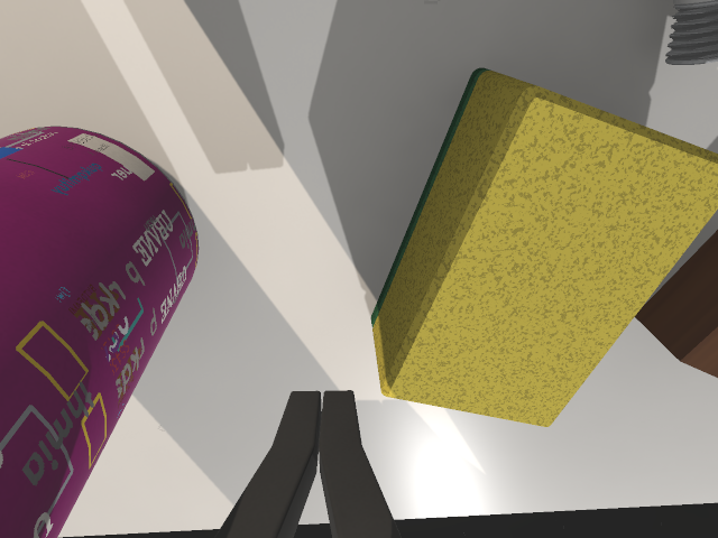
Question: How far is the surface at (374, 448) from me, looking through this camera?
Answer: 0.204 meters.

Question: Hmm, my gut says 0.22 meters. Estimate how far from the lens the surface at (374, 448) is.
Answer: 0.204 meters.

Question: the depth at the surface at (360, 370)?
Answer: 0.179 meters.

